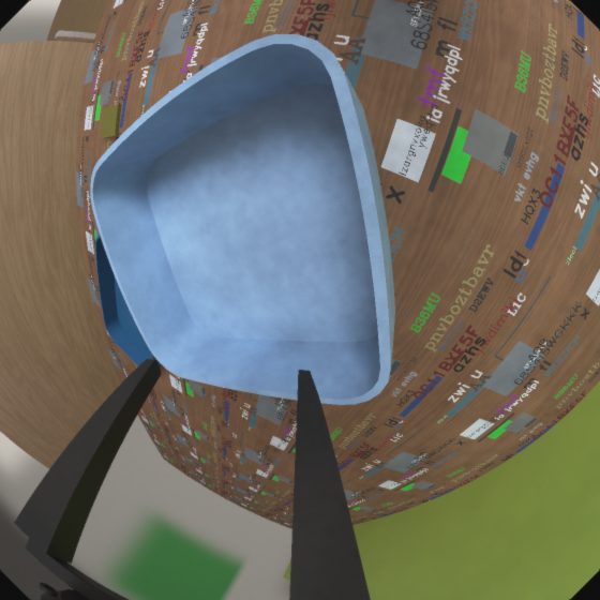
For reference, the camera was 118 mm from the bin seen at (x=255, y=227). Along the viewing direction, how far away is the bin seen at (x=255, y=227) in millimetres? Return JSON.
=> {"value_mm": 118}
